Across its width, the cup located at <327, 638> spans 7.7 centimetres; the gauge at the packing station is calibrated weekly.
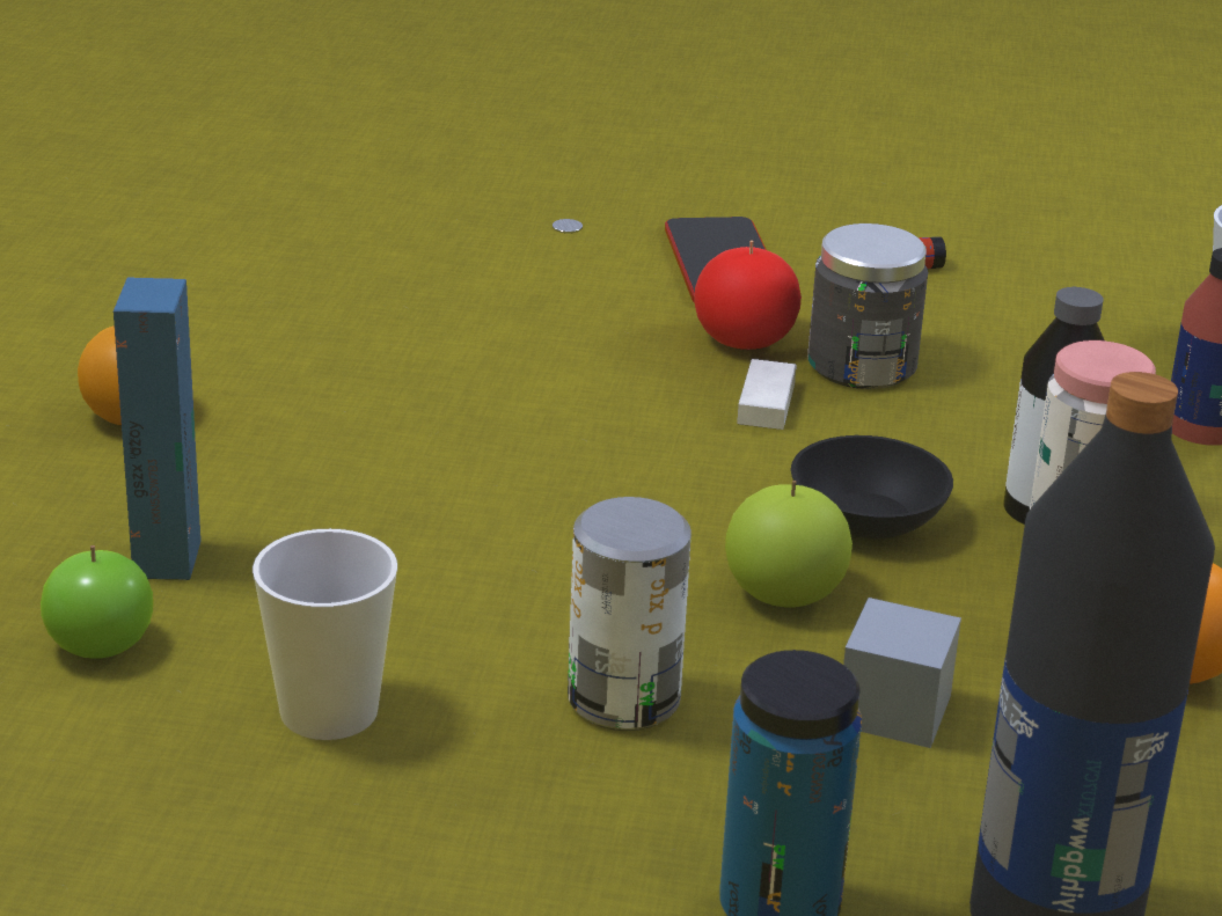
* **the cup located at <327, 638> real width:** 7.7 centimetres
